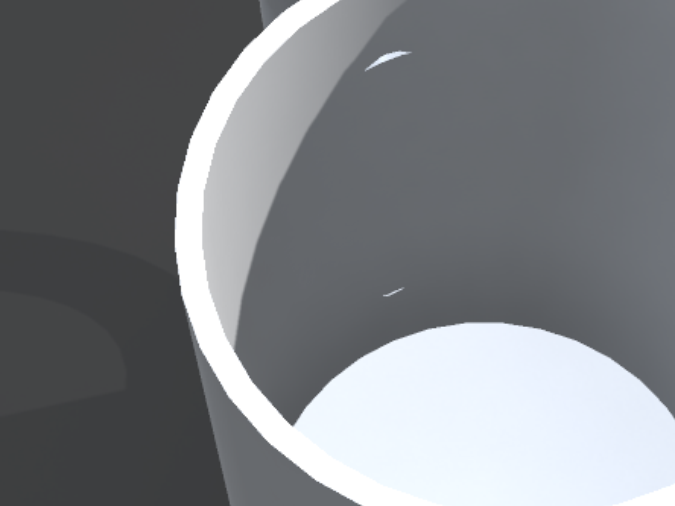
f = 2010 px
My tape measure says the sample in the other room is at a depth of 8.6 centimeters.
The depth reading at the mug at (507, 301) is 32.8 centimeters.
